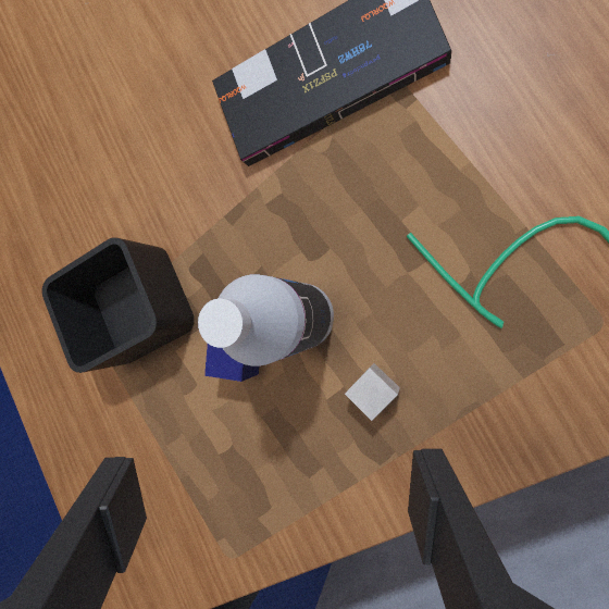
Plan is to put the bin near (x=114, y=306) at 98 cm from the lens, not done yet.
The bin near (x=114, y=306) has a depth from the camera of 48 cm.
